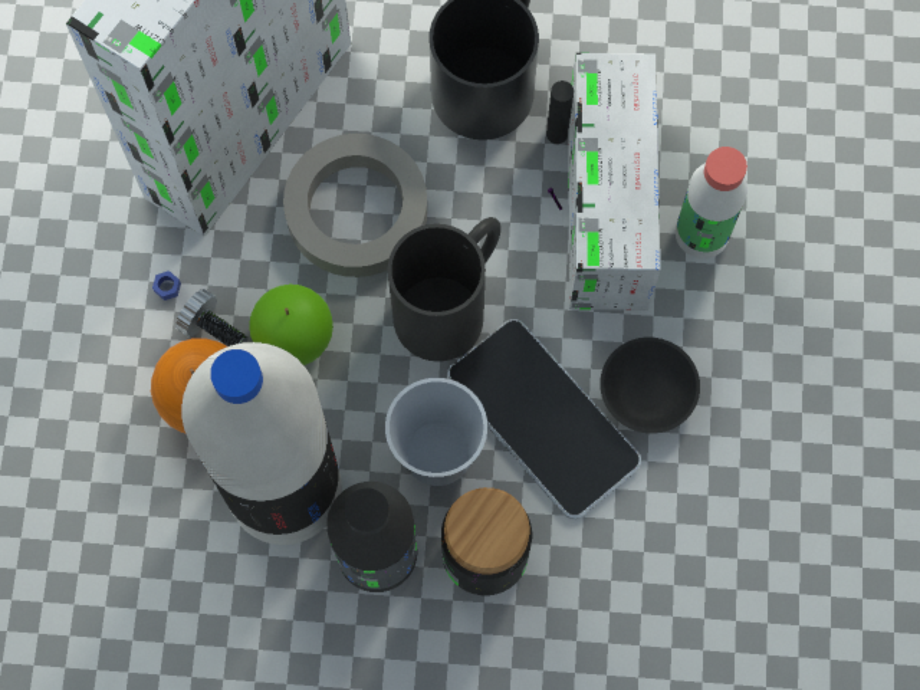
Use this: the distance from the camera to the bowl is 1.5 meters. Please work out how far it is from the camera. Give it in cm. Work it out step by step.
Distance from the camera = 150.0 cm (as stated)
Answer: 150.0 cm
